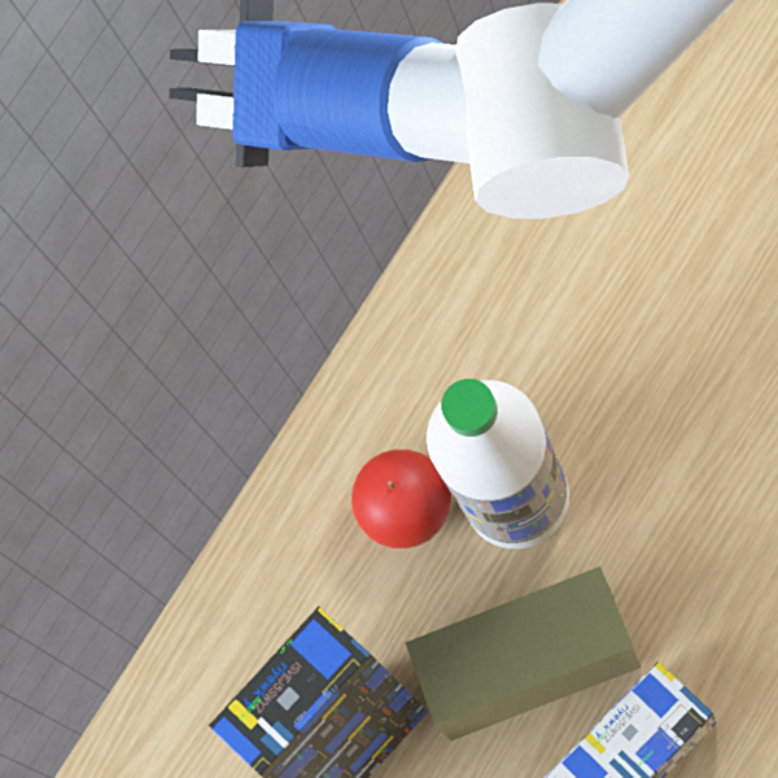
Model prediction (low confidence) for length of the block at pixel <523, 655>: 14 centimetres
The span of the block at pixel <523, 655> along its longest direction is 12 centimetres.
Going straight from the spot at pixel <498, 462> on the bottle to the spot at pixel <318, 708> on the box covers 17 centimetres.
